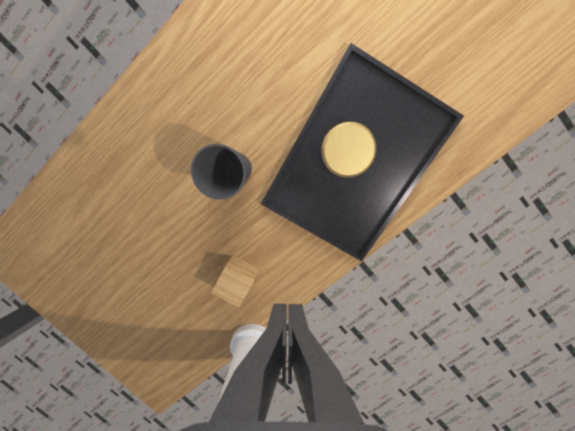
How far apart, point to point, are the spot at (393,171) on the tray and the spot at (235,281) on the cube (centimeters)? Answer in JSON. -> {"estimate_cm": 33.2}
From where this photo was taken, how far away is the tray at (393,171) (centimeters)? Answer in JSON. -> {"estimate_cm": 44.3}
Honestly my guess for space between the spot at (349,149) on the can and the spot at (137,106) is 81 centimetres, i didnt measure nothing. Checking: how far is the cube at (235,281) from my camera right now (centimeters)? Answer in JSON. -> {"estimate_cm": 44.6}
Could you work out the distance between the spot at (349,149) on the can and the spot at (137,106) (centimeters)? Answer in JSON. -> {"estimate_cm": 36.2}
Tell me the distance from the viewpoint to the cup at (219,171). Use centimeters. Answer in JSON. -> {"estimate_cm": 43.7}
